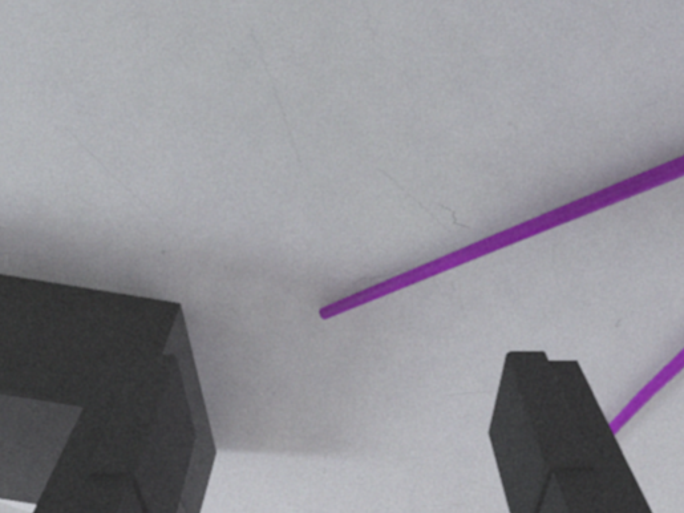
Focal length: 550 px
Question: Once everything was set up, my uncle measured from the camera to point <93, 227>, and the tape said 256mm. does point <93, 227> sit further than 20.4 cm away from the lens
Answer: Yes.

